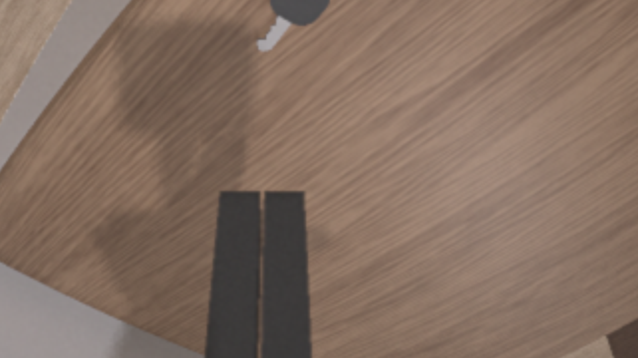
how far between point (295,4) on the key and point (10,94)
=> 1.42 metres
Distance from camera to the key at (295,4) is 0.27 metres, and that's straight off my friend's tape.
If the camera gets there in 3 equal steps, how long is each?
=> 0.09 metres
